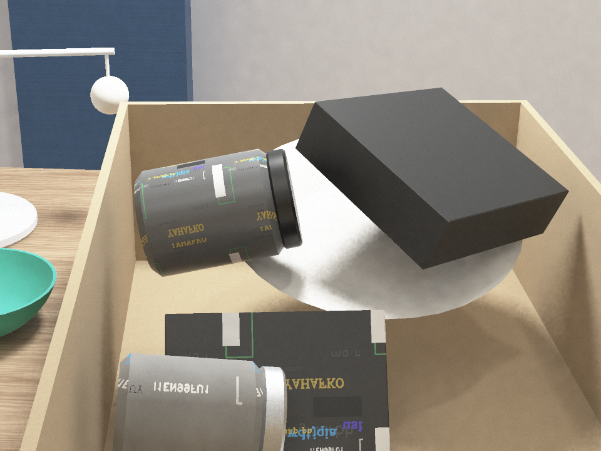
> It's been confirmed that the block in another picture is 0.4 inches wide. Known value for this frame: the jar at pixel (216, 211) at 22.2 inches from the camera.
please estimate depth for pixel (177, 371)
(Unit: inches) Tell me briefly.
18.2 inches from the camera.
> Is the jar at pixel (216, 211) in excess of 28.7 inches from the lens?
nope
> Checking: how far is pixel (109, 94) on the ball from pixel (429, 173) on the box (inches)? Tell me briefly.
I get 11.9 inches.
